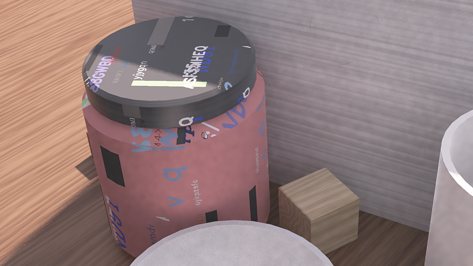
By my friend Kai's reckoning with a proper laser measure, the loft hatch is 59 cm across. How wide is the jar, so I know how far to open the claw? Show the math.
Distance from the camera ≈ 33.1 cm
Endpoints: (92, 150), (265, 110)
Size in the image = √((265 - 92)² + (150 - 110)²) = 178 px
Focal length ≈ 700 px
True size = distance from the camera · size in the image / focal length = 33.1 · 178 / 700 = 8.4 cm
